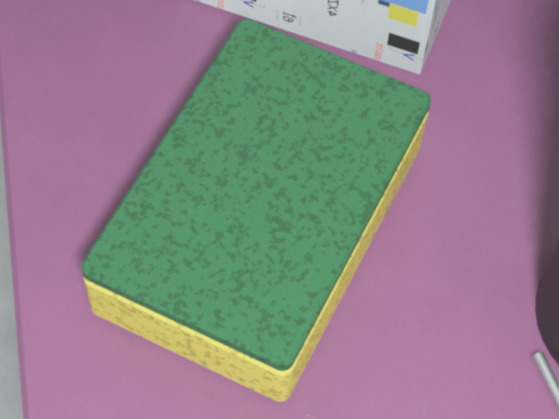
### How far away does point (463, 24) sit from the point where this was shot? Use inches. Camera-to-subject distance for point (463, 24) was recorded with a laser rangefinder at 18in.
The camera is 18in from point (463, 24).

